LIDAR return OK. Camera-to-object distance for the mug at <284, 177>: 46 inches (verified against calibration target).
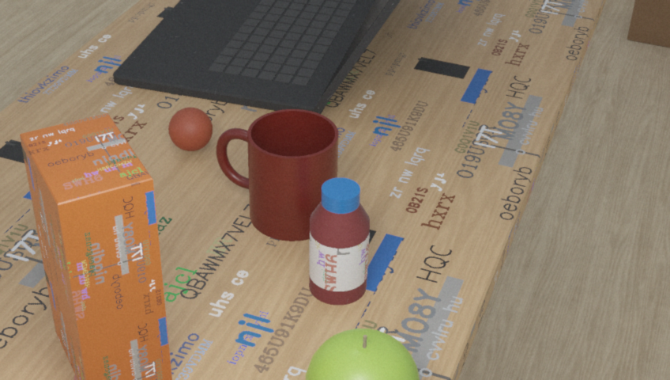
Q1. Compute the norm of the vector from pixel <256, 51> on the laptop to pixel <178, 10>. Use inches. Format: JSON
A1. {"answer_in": 7.3}

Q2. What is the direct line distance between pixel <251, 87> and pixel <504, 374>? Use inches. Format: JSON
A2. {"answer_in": 43.1}

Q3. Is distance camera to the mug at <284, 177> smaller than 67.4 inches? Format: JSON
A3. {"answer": true}

